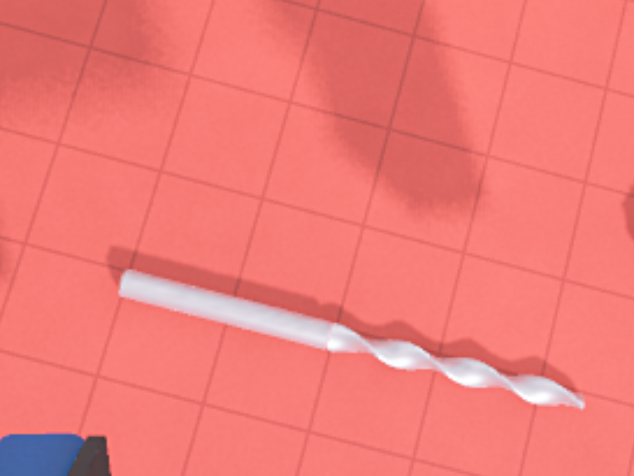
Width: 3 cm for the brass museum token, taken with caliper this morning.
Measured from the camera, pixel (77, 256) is 15 cm away.
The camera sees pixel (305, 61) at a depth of 16 cm.
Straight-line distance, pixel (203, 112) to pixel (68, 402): 4 cm.
